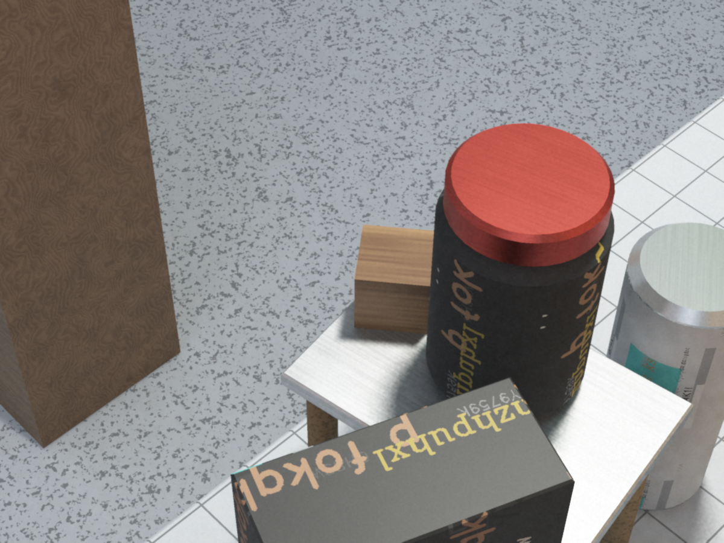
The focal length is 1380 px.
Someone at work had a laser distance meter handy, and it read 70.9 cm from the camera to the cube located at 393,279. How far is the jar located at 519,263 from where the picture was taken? Around 60.7 cm.
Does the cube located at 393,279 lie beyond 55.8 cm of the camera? Yes.
